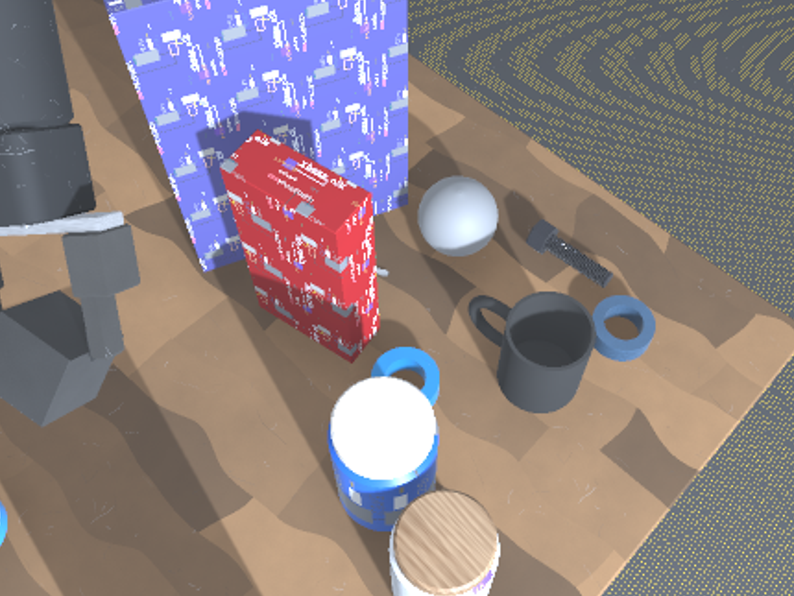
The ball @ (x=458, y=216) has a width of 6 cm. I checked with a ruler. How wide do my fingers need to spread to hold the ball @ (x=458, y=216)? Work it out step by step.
Physical size ≈ 6.0 cm (given)
So the width is 6.0 cm.
